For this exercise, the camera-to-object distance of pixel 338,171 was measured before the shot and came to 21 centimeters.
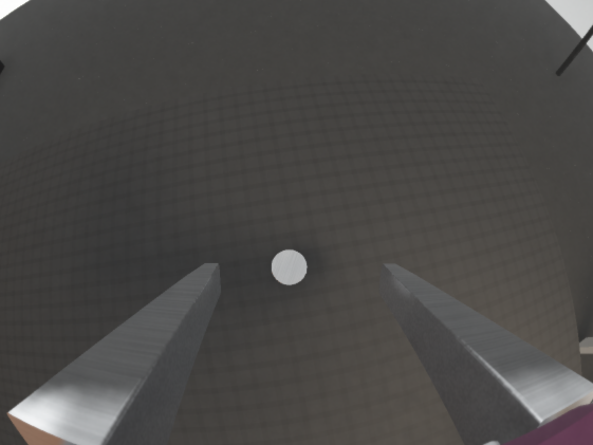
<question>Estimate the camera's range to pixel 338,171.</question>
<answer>21 centimeters</answer>
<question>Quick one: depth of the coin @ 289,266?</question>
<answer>roughly 18 centimeters</answer>
